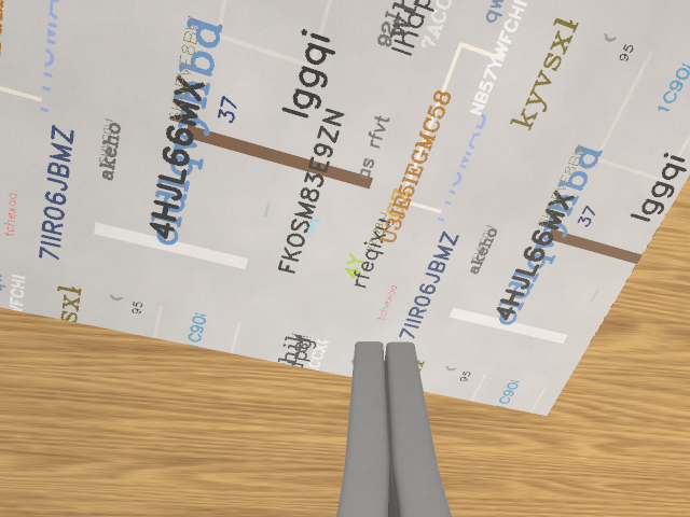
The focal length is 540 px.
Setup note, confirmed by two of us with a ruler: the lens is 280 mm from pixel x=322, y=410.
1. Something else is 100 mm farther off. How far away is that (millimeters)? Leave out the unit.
380
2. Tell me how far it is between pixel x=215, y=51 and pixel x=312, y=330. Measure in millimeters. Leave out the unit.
129
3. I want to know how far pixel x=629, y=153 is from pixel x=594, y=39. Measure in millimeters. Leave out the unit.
53
